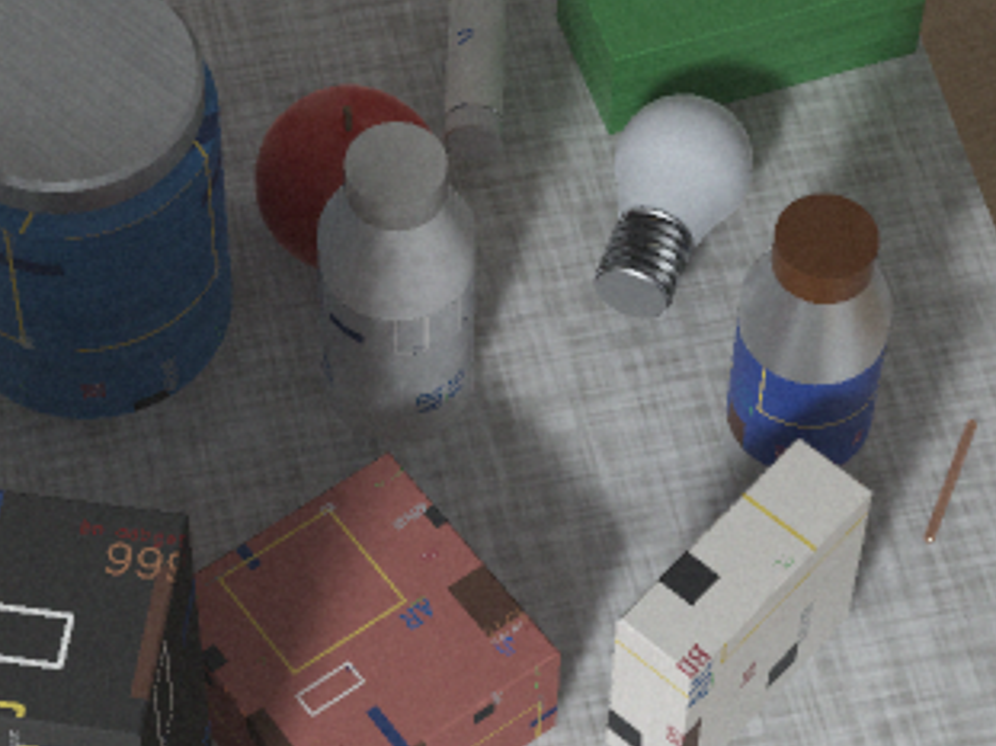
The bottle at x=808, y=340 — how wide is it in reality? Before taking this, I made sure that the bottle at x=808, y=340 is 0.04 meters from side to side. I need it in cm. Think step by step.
Actual size ≈ 4.0 cm (given)
So the width is 4.0 cm.
